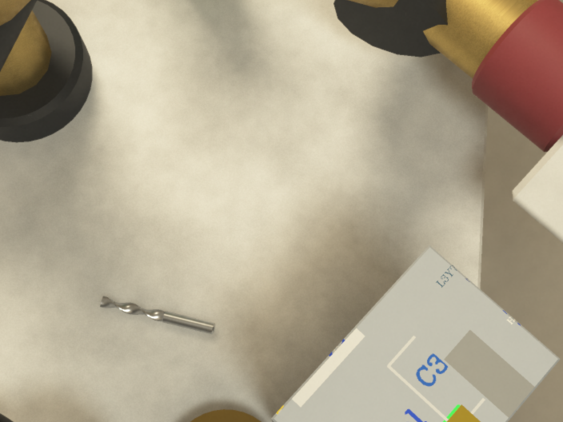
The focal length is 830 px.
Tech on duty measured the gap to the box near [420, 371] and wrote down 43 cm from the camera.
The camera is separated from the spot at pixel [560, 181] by 56.7 cm.
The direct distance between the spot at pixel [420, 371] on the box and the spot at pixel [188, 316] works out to 27.7 cm.
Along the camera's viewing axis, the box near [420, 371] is 43 cm out.
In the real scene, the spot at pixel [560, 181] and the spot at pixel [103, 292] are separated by 36.3 cm, point to point.
